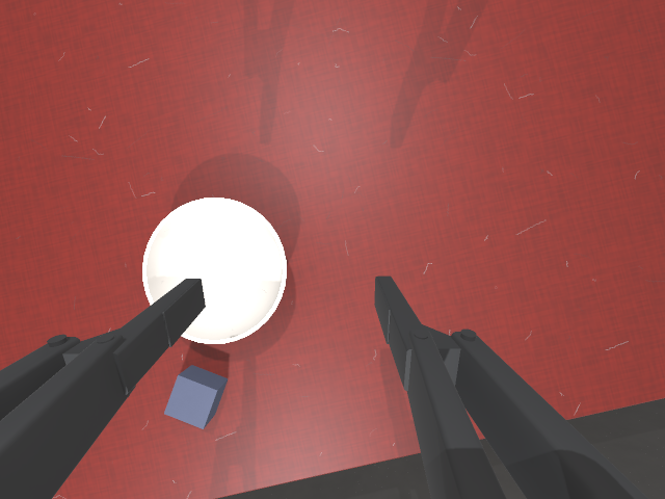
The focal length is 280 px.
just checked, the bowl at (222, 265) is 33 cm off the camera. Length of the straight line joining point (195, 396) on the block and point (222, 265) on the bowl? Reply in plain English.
In the real scene, point (195, 396) on the block and point (222, 265) on the bowl are separated by 14.3 cm, point to point.
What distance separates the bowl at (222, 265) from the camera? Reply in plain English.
Seen from the camera, the bowl at (222, 265) lies at a depth of 33 cm.
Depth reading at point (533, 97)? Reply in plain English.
The depth at point (533, 97) is 32.6 cm.
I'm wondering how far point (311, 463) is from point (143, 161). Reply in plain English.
As the crow flies, point (143, 161) to point (311, 463) is 40.8 cm.
